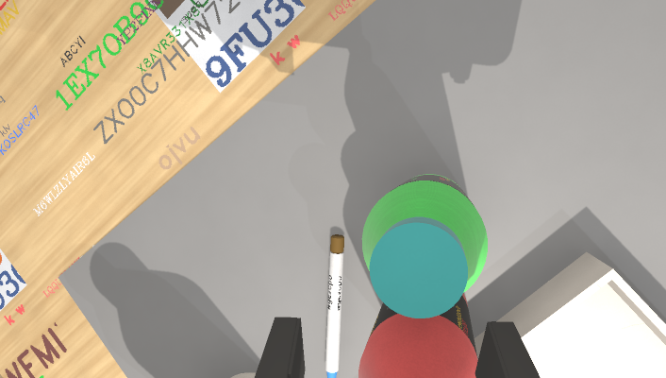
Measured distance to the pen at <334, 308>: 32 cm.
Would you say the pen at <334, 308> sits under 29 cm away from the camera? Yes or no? No
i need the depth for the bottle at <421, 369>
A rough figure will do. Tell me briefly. The range from the camera to the bottle at <421, 369> is 18 cm.
